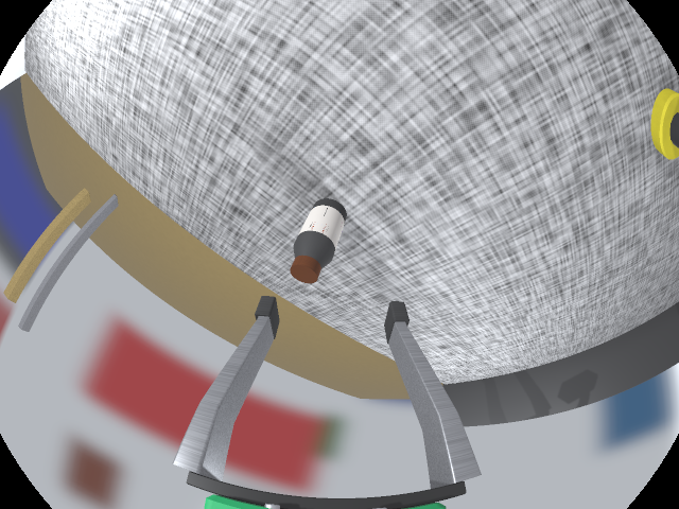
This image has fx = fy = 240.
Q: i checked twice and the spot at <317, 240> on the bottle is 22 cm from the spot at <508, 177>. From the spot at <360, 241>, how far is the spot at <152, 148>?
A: 37.1 cm
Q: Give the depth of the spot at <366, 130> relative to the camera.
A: 21.5 cm
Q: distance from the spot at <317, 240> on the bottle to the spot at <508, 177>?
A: 22 cm
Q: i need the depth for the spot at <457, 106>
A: 17.1 cm
